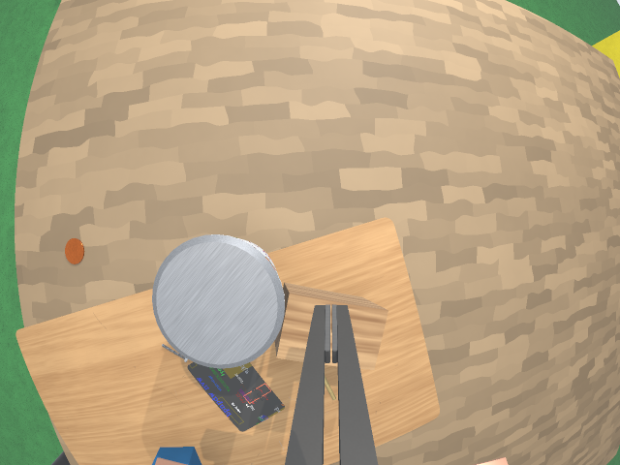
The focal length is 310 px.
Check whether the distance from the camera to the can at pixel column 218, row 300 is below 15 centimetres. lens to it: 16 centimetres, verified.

No.

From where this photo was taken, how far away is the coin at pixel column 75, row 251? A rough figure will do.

The depth is 25 centimetres.

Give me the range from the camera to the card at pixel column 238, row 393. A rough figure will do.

The depth is 27 centimetres.

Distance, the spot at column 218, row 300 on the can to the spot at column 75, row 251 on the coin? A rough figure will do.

Straight line: 21 centimetres.

